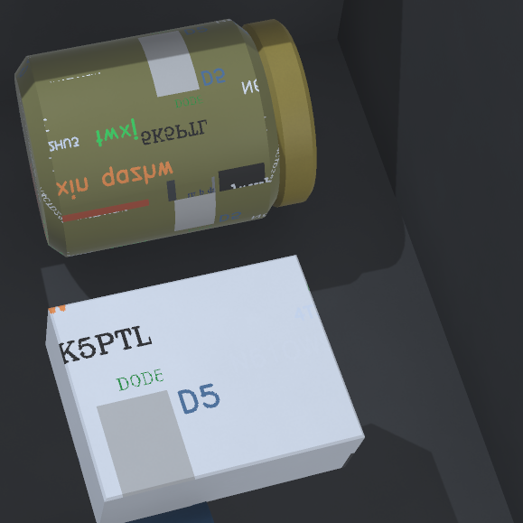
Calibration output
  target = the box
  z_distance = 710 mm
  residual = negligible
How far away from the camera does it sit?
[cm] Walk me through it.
Depth = 71.0 cm (from the question)
So the depth is 71.0 cm.
